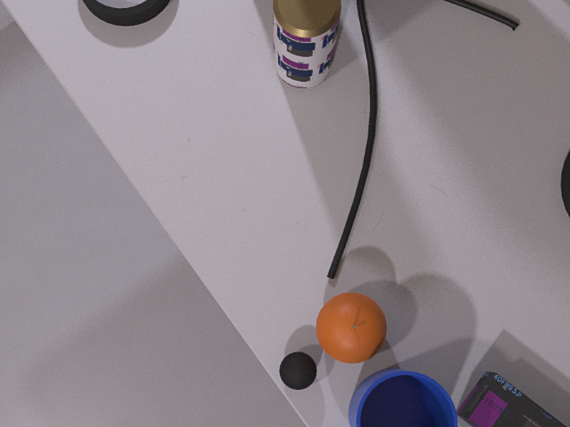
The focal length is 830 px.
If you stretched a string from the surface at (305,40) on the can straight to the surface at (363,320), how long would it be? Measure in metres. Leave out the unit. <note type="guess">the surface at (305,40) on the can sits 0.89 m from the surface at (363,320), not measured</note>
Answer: 0.229
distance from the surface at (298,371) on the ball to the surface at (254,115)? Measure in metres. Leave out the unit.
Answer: 0.235
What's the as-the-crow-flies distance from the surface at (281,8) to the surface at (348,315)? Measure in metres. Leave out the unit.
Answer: 0.25
